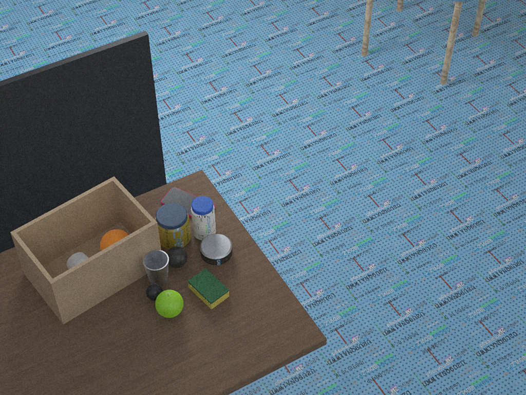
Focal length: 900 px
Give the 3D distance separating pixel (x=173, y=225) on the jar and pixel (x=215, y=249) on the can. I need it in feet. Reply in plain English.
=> They're about 0.4 feet apart.
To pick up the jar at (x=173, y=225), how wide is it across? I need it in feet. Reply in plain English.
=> Something like 0.3 feet.
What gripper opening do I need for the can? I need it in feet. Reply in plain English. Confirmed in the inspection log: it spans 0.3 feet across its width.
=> 0.3 feet
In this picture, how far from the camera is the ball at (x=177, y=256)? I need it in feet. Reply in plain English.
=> The depth is 8.2 feet.
